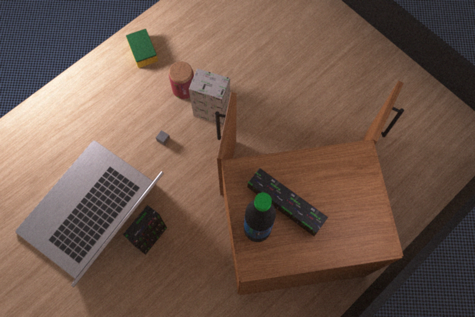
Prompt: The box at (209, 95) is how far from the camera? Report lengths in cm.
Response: Approximately 137.5 centimeters.

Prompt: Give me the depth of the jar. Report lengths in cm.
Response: Approximately 146.1 centimeters.

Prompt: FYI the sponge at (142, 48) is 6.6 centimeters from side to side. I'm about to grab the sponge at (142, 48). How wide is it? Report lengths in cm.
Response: 6.6 centimeters.

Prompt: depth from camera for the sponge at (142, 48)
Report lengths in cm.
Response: Approximately 157.8 centimeters.

